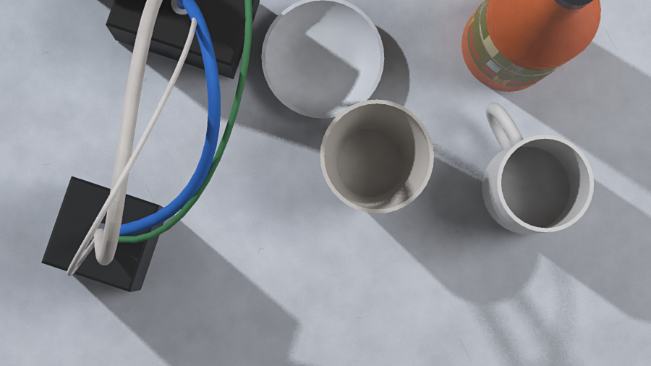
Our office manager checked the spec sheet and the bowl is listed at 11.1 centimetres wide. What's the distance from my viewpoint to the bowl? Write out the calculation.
Actual size = 11.1 cm, as given
Edges: (268, 85), (375, 26)
Size in pixels = √((375 − 268)² + (85 − 26)²) = 122 px
Focal length ≈ 1670 px
Depth = focal length × actual size / size in pixels = 1670 × 11.1 / 122 = 151.9 cm
